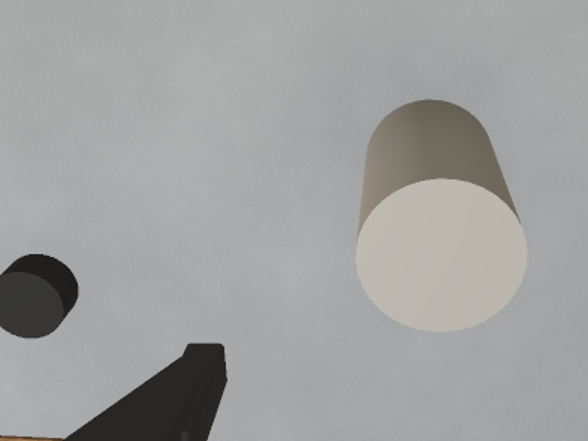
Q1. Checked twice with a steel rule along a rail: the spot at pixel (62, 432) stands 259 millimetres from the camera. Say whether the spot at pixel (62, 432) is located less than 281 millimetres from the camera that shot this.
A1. Yes.

